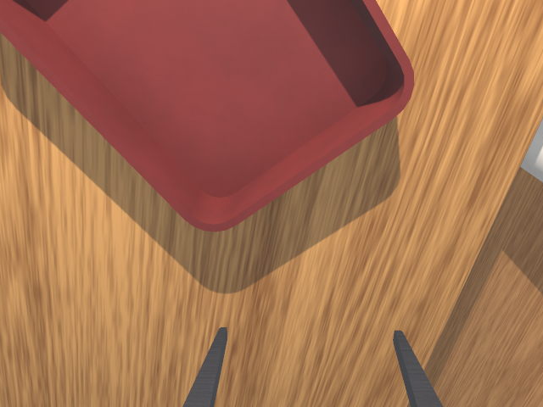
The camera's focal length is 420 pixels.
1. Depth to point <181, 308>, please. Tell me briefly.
Looks like 43 cm.
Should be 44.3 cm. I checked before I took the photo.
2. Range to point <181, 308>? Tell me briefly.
According to the information above, 44.3 cm.
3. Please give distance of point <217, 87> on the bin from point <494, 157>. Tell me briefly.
24.9 cm
